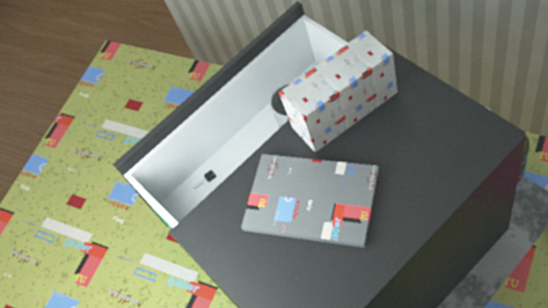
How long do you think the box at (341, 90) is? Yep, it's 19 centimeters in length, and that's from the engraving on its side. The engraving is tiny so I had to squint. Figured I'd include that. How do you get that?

Physical size = 19.0 cm (as stated)
Answer: 19.0 cm
